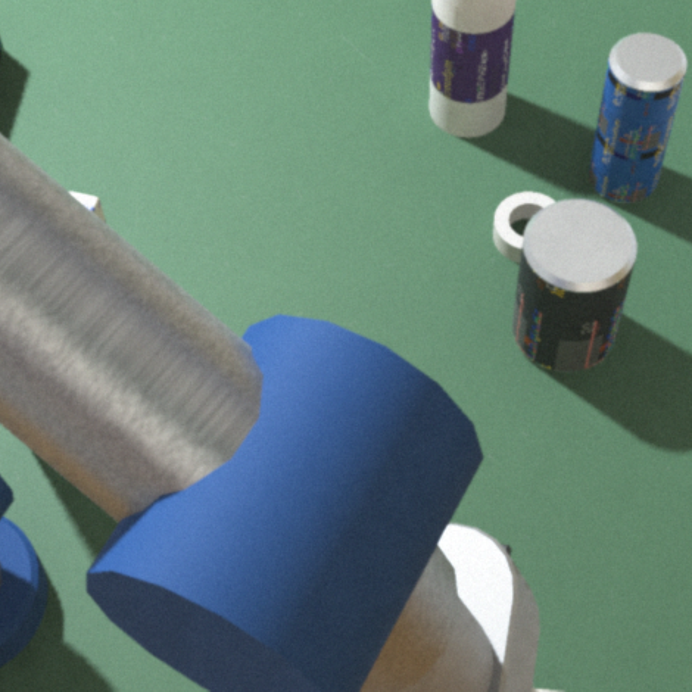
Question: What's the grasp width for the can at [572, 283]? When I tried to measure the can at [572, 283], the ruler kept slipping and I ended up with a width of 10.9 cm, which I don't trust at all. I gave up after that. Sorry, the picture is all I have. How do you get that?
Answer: Depth ≈ 93.8 cm
Endpoints: (518, 276), (625, 294)
Size in pixels = sqrt((625 - 518)^2 + (294 - 276)^2) = 109 px
Focal length ≈ 1430 px
Real size = depth * size in pixels / focal length = 93.8 * 109 / 1430 = 7.1 cm
